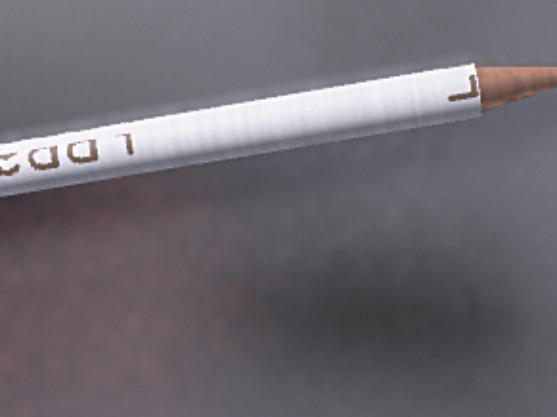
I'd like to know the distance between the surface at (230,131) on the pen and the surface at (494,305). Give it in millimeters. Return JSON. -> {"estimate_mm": 60}
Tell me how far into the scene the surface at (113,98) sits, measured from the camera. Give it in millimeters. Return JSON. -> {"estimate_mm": 195}
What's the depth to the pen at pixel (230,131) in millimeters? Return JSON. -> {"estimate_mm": 184}
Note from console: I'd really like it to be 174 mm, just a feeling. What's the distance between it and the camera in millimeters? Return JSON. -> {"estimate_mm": 184}
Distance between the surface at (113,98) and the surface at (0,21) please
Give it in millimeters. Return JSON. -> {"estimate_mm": 25}
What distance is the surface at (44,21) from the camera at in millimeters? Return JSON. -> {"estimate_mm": 194}
